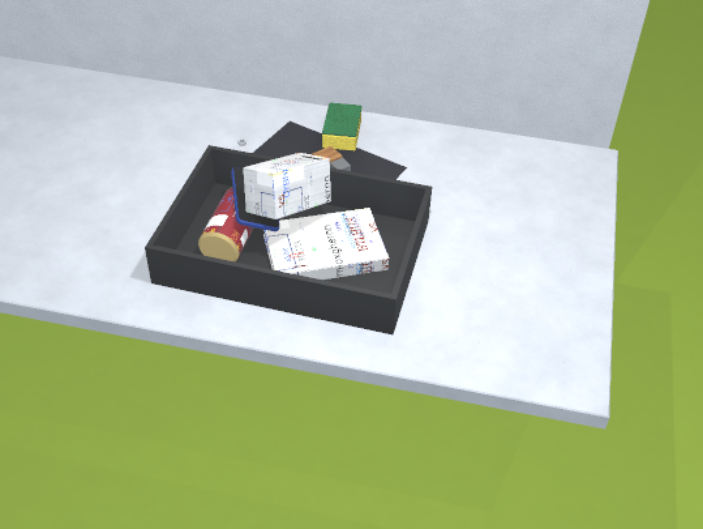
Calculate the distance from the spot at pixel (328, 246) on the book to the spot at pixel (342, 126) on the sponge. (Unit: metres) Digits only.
0.31
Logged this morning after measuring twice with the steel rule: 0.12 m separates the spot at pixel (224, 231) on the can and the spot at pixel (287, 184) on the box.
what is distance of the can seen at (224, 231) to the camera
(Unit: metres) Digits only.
1.37
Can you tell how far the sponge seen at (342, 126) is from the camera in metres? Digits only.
1.62
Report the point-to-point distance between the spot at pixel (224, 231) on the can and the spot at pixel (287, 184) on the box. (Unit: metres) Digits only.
0.12
